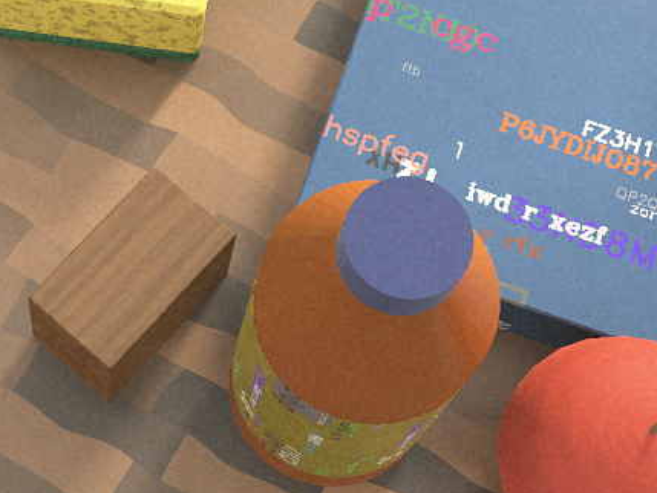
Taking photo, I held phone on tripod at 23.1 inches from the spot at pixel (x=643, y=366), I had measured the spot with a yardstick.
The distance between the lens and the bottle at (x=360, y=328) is 19.6 inches.
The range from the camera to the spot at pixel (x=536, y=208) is 25.4 inches.
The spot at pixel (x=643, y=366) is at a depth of 23.1 inches.
